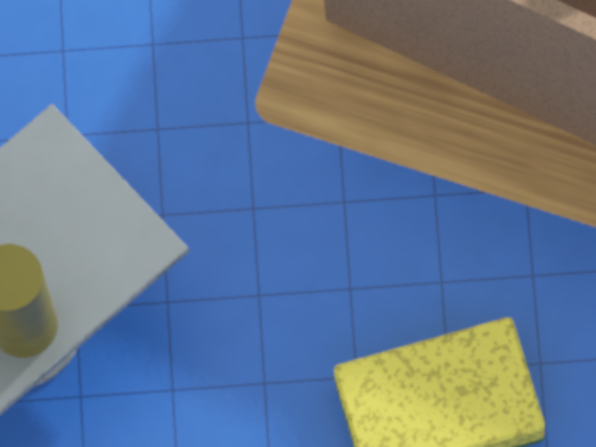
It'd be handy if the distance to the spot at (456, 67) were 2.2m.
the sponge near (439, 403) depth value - 2.56m
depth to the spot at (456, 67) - 2.63m
